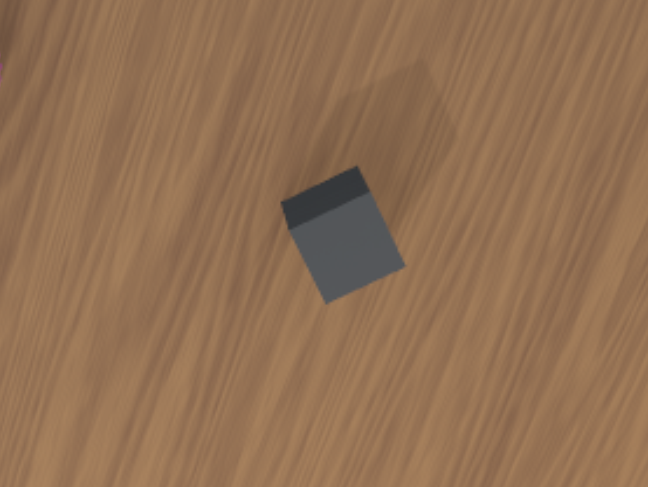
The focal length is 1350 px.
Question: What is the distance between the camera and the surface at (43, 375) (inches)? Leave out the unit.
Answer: 18.2

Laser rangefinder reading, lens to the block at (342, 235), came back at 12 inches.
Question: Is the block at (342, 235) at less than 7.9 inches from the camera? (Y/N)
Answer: N

